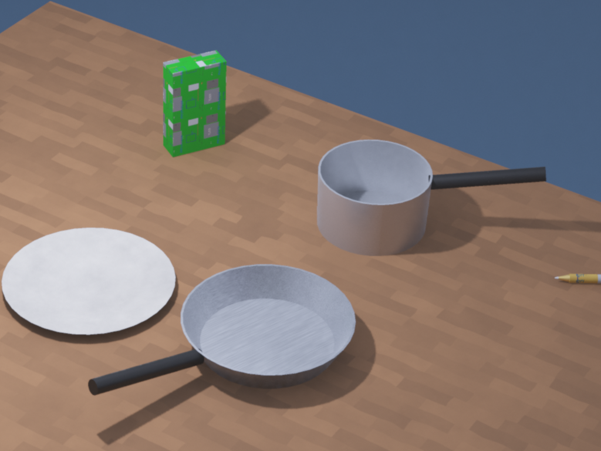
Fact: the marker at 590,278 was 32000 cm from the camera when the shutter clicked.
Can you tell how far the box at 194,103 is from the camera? 286 cm
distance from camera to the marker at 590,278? Roughly 268 cm. The 32000 cm figure must have the wrong number or unit.
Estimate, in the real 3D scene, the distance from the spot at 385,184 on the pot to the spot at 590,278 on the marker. 36 cm
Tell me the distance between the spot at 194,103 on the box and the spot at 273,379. 59 cm
